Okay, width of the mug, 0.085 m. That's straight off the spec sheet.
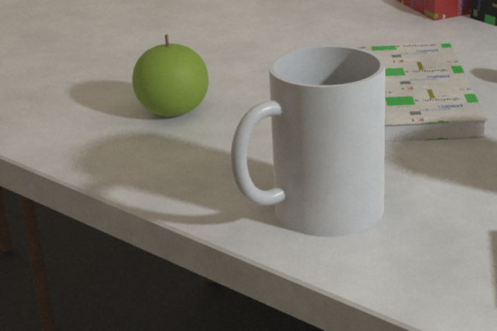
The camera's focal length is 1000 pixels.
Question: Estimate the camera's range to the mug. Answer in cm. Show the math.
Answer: True span = 8.5 cm (as stated)
Endpoints: (233, 140), (384, 141)
Span in the image = sqrt((384 - 233)**2 + (141 - 140)**2) = 151 px
Depth = focal length * true span / span in the image = 1000 * 8.5 / 151 = 56.3 cm
